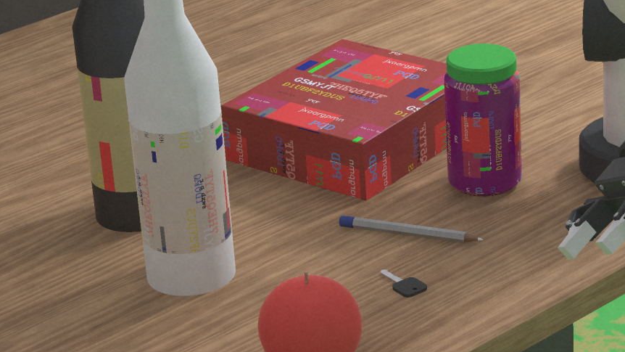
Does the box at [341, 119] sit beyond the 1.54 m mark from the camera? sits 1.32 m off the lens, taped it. no
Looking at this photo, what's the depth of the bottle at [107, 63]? 1.23 m
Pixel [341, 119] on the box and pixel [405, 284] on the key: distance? 0.17 m
